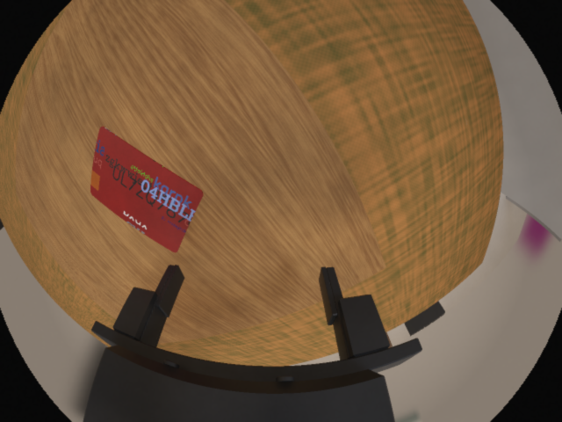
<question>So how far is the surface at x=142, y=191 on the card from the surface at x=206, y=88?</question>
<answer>Somewhere around 0.069m.</answer>
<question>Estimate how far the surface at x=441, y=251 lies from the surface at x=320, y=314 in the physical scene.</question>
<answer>Around 0.137m, point to point.</answer>
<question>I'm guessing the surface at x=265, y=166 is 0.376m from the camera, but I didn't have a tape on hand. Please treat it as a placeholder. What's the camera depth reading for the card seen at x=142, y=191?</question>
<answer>The depth is 0.088m.</answer>
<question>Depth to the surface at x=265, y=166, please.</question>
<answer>Close to 0.088m.</answer>
